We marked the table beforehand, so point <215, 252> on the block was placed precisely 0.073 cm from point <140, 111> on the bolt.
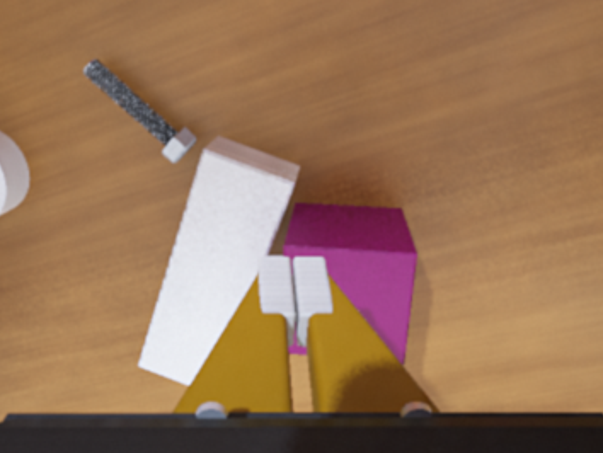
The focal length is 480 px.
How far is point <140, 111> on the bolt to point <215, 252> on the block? Roughly 0.073 m. The 0.073 cm figure must have the wrong number or unit.
